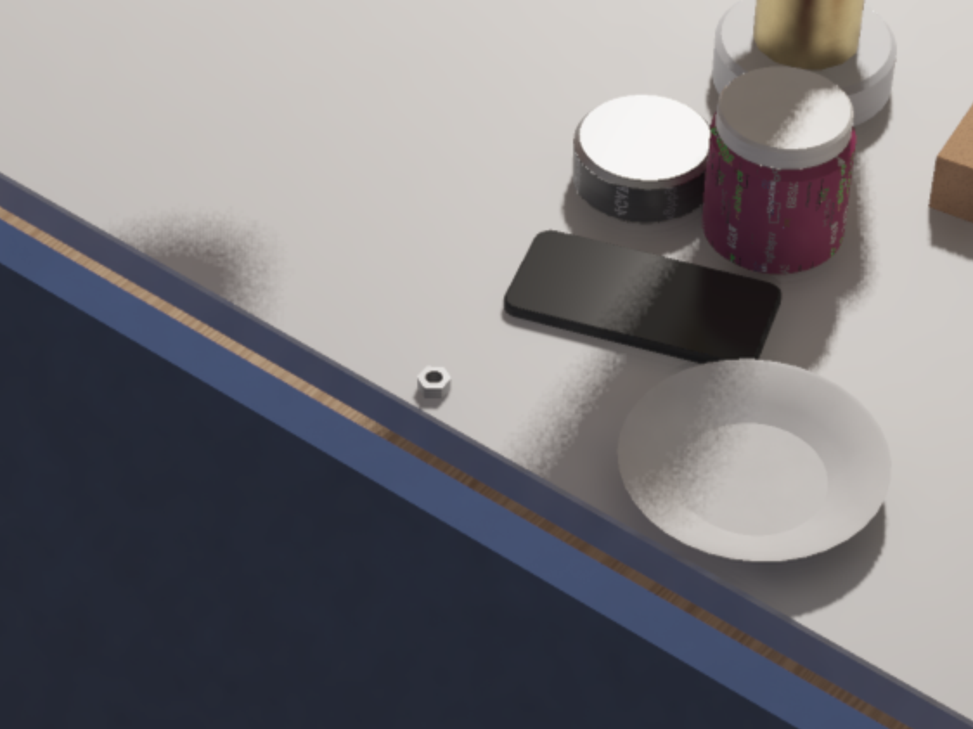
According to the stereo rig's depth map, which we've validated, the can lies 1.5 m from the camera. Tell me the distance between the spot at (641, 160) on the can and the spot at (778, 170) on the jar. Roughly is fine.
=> about 0.1 m
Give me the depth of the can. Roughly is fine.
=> 1.5 m
